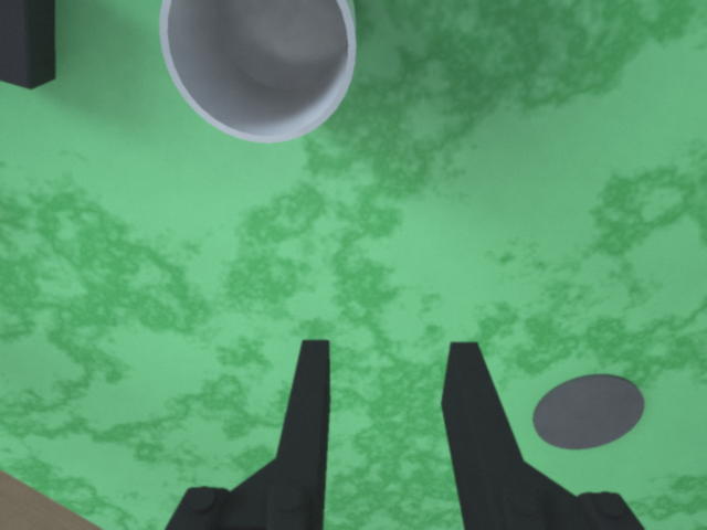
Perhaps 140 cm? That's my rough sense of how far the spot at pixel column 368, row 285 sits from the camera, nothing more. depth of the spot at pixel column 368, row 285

35.7 cm

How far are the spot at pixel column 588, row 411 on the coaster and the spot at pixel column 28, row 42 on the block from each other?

46.7 cm

